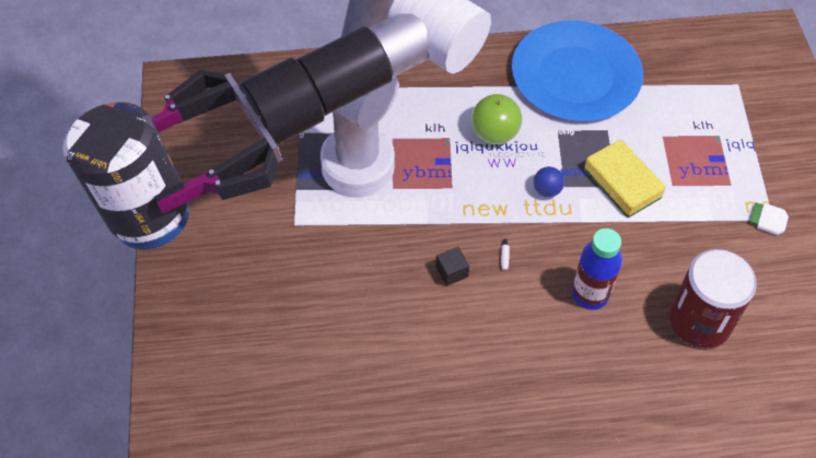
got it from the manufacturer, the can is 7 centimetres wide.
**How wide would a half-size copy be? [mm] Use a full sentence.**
That comes to 35 millimetres.

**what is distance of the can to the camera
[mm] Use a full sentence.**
The depth of the can is 1146 millimetres.

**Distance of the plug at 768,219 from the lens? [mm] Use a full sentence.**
Along the camera's viewing axis, the plug at 768,219 is 1322 millimetres out.

